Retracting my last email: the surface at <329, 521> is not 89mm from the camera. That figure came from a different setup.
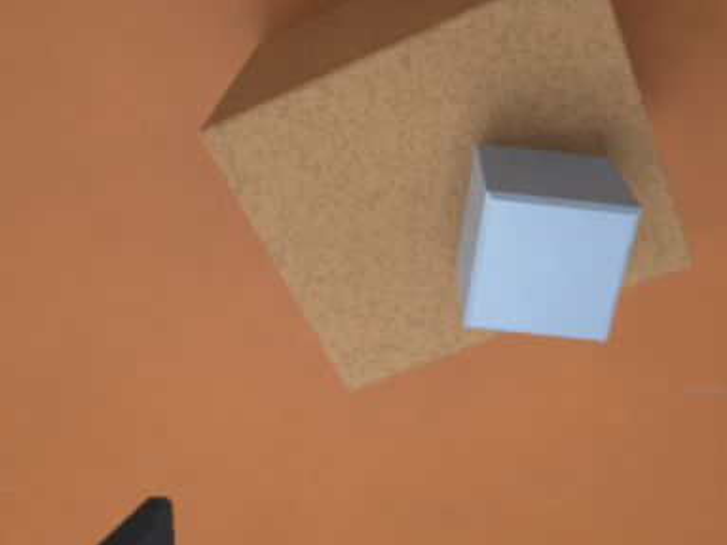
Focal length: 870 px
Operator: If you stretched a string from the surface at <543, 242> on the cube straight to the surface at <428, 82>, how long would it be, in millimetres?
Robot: 47
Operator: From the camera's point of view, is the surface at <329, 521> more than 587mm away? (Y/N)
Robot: N
